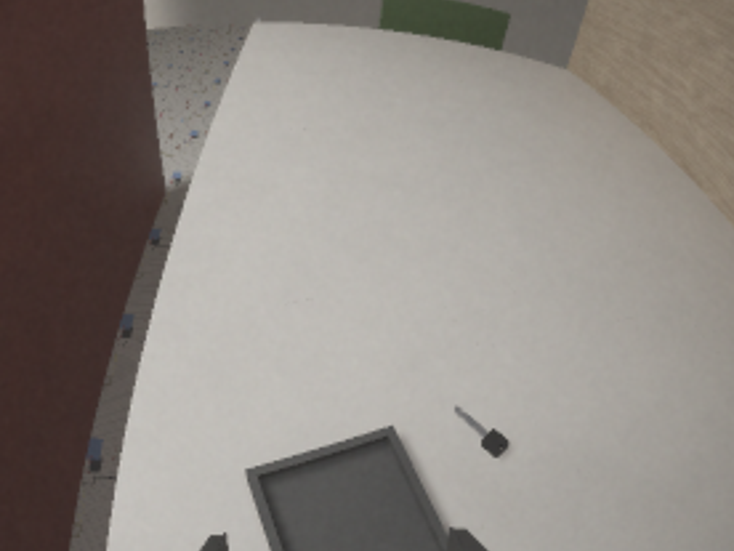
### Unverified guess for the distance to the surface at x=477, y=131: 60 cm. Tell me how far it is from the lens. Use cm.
77.6

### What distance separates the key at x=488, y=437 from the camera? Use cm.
33.2

